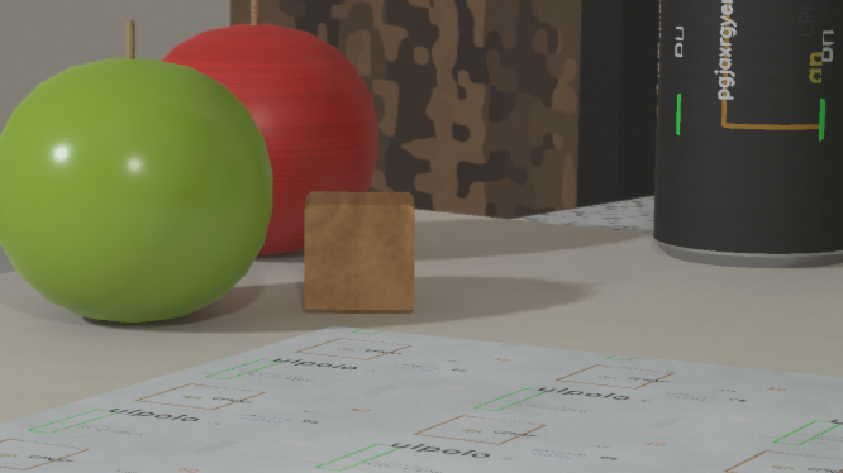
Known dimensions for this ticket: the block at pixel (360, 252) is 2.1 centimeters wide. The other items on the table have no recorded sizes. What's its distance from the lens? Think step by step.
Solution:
Actual size = 2.1 cm (your figure)
Opposite edges: (305, 252), (414, 252)
Size in the image = 414 - 305 = 109 px
Focal length ~ 2850 px
Distance from the camera = focal length * actual size / size in the image = 2850 * 2.1 / 109 = 54.9 cm
